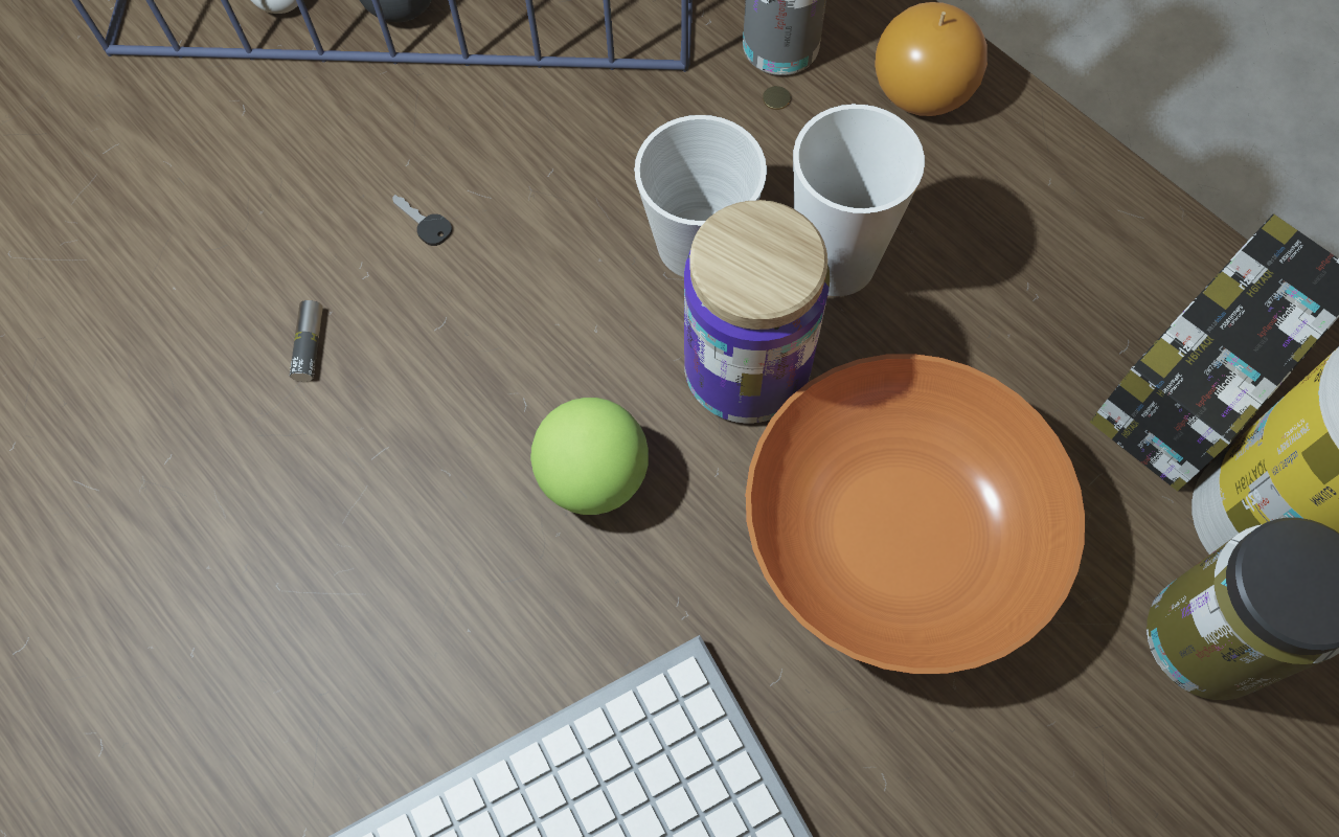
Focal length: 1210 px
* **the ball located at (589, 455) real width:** 65 mm
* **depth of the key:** 787 mm
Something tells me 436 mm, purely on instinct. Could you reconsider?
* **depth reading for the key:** 787 mm
